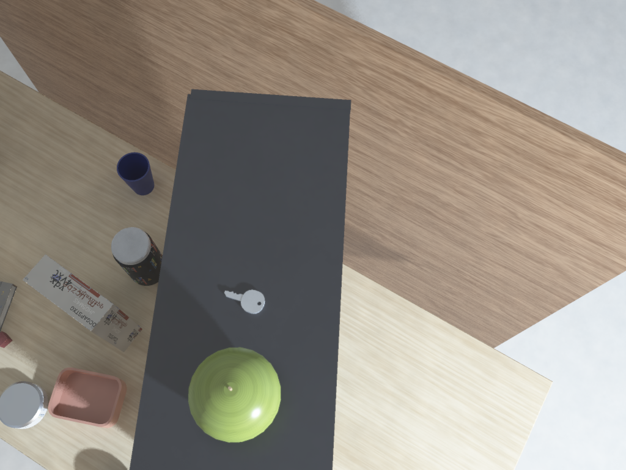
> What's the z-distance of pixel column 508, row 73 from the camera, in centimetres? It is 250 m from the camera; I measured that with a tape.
Roughly 249 cm. The 250 m figure must have the wrong number or unit.
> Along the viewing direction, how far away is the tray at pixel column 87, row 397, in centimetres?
119.7 cm.
